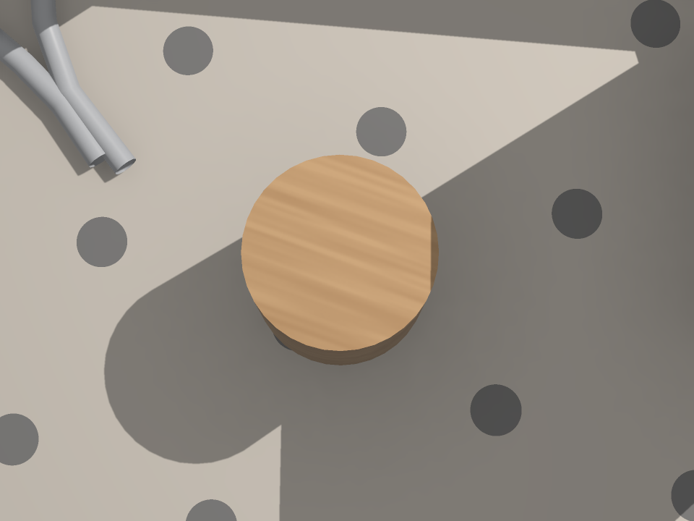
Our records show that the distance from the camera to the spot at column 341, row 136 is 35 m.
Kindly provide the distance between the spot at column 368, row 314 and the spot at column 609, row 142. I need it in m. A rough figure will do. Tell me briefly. About 0.1 m.
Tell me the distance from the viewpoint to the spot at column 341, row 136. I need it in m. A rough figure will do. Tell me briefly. That 35 m doesn't fit this picture. I'd estimate 0.42 m.
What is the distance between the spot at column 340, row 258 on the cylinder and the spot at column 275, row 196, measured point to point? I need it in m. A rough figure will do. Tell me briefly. Looks like 0.02 m.
